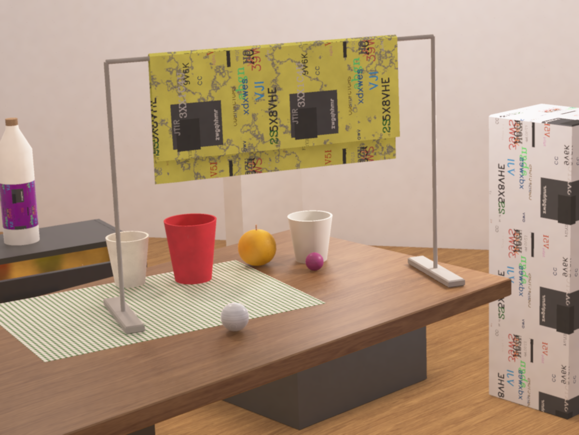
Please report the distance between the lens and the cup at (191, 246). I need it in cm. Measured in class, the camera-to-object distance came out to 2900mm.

290 cm, going by the figure you gave.

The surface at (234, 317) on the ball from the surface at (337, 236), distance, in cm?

481 cm

